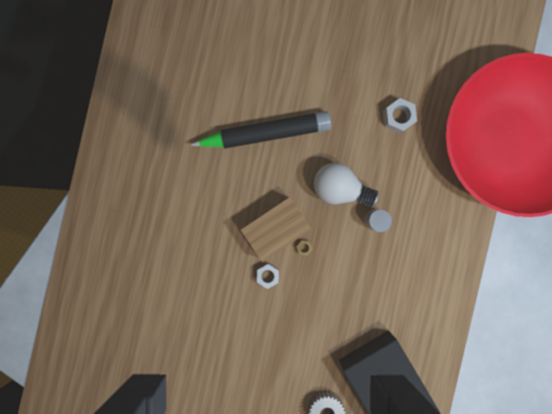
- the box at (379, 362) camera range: 36.3 cm
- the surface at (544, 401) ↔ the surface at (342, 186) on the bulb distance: 28.1 cm
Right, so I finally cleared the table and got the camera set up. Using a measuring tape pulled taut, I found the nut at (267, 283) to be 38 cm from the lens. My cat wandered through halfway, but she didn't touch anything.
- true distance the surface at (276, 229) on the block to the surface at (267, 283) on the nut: 5.2 cm
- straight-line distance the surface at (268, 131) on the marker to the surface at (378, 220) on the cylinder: 12.4 cm
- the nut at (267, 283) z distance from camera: 38 cm
